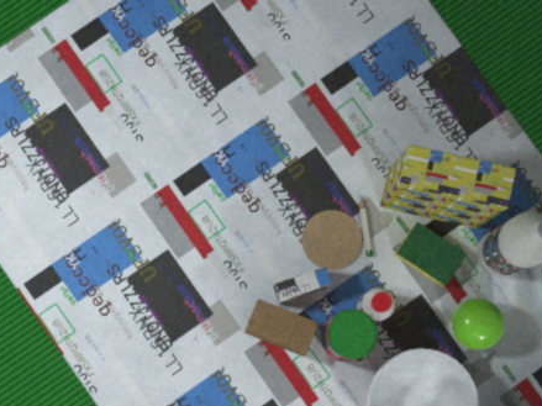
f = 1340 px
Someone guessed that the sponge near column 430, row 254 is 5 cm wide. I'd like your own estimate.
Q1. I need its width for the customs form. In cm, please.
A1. 6 cm

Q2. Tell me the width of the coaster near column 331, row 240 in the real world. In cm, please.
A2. 9 cm

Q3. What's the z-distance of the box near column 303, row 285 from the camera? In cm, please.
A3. 201 cm

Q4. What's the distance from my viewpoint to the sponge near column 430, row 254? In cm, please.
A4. 206 cm

